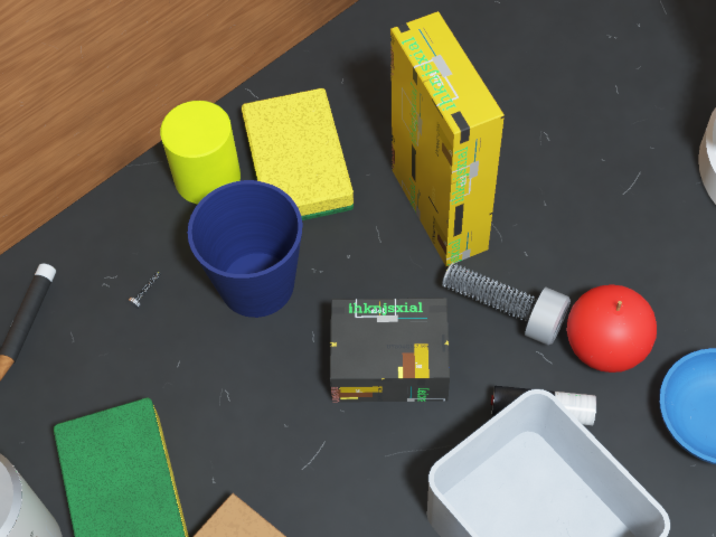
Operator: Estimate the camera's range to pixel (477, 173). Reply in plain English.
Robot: I'd say 32.4 inches.
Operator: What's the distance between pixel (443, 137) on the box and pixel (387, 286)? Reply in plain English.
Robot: They're about 6.2 inches apart.
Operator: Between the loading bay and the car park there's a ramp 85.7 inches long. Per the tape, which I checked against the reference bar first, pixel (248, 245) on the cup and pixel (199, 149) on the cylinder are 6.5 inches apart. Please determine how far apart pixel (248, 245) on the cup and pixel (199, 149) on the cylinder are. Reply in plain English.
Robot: It comes to 6.5 inches.
